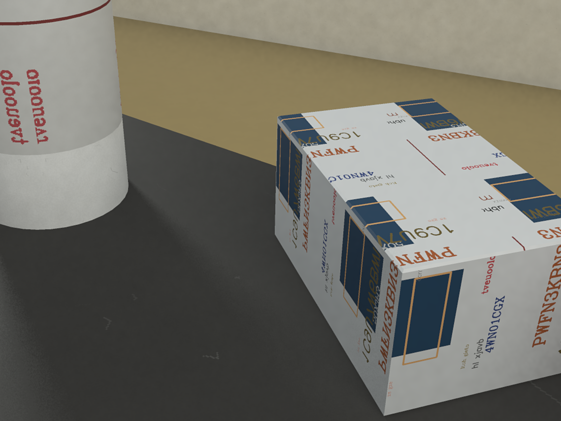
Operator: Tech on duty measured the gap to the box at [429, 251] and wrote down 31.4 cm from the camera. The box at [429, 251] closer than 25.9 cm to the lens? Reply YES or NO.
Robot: NO
